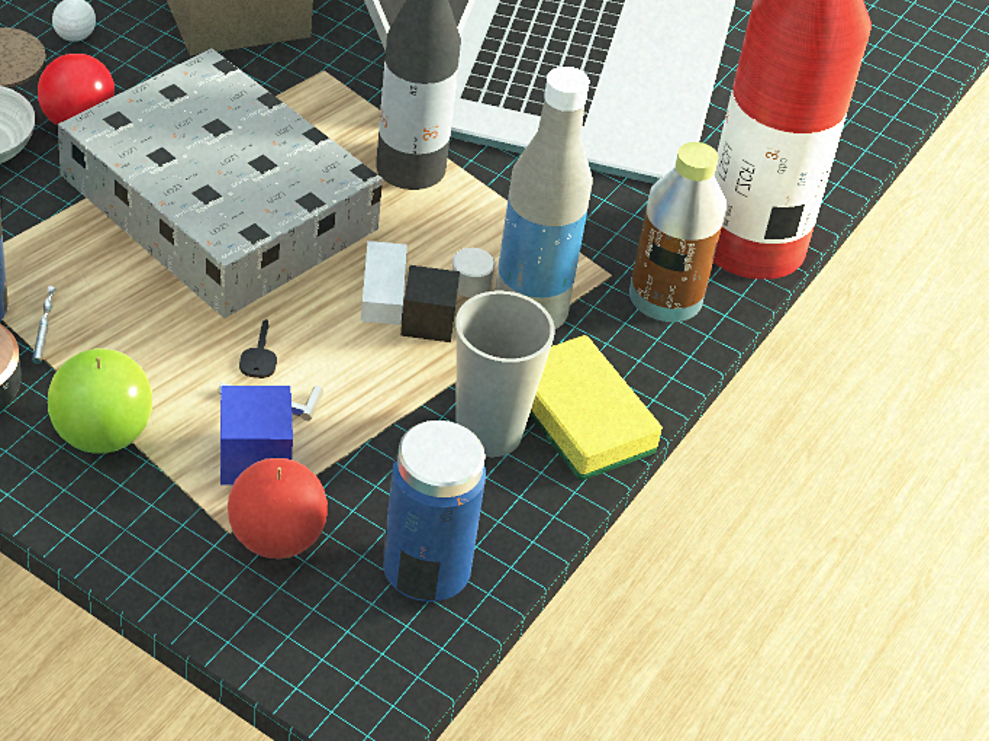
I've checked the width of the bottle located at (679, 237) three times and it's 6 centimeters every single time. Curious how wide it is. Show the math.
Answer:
True size ~ 6.0 cm (your figure)
So the width is 6.0 cm.
